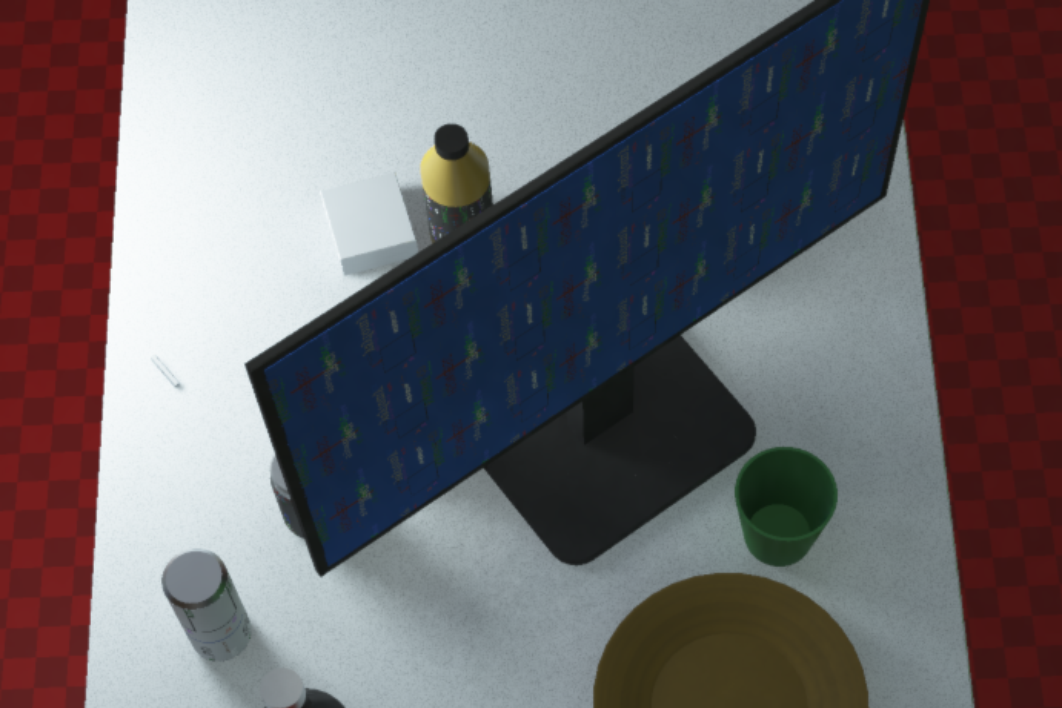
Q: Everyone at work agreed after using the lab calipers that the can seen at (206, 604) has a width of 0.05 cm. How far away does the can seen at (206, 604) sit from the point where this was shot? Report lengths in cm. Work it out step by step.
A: 0.05 cm can't be right, so I'll go by the picture.
Actual size ≈ 5.0 cm
Opposite edges: (179, 619), (235, 591)
Apparent size = √((235 − 179)² + (619 − 591)²) = 63 px
Focal length ≈ 2130 px
Distance = focal length × actual size / apparent size = 2130 × 5.0 / 63 = 169.0 cm
